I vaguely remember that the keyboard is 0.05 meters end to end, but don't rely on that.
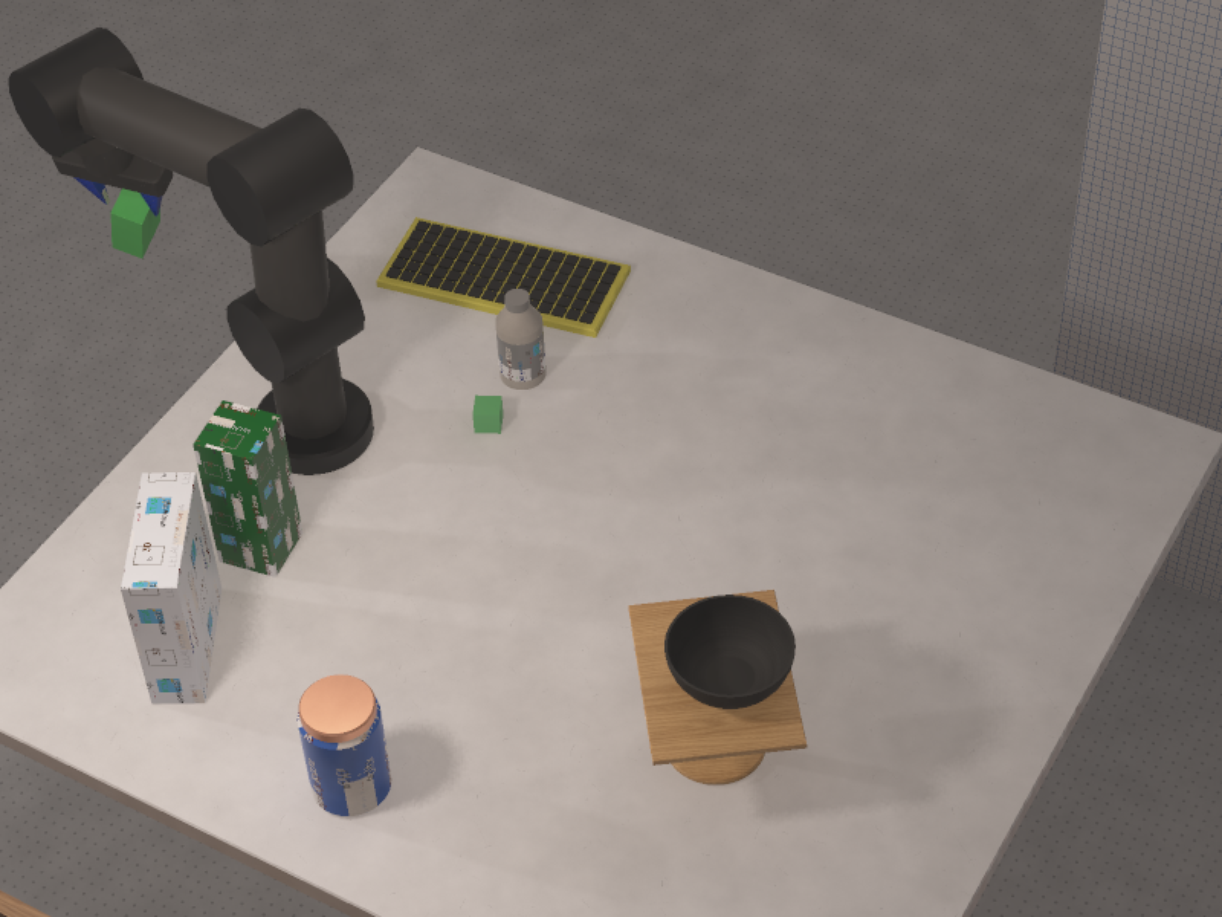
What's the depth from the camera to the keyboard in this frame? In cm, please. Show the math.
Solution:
Actual size ~ 30.0 cm
Opposite edges: (394, 251), (613, 301)
Size in pixels = sqrt((613 - 394)**2 + (301 - 251)**2) = 225 px
Focal length ~ 2480 px
Depth = focal length * actual size / size in pixels = 2480 * 30.0 / 225 = 330.7 cm
